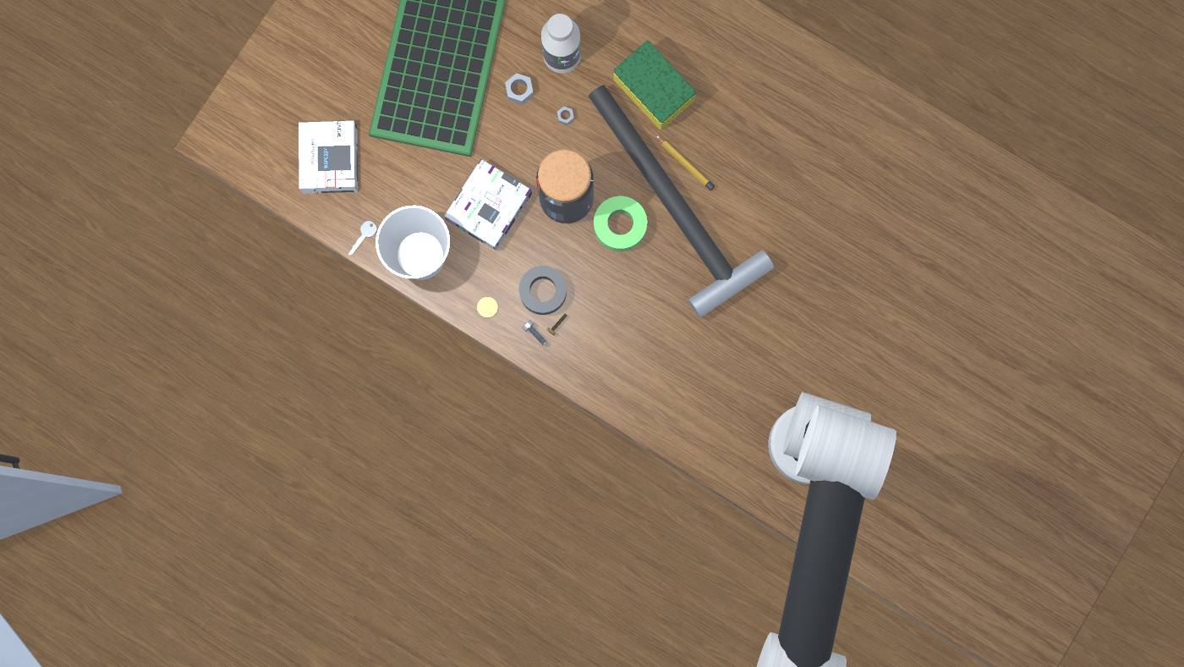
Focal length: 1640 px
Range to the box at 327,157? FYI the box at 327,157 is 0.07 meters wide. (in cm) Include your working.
True span = 7.0 cm (given)
Edge pixels: (298, 157), (357, 157)
Span in pixels = 357 - 298 = 59 px
Depth = focal length * true span / span in pixels = 1640 * 7.0 / 59 = 194.6 cm
